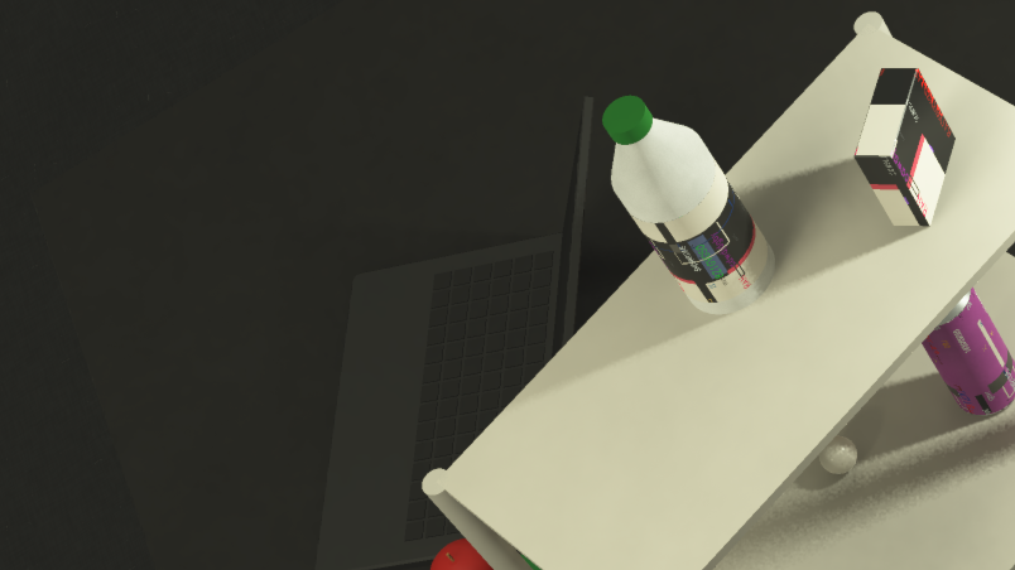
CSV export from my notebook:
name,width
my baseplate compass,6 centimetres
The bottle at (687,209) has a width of 6 centimetres.
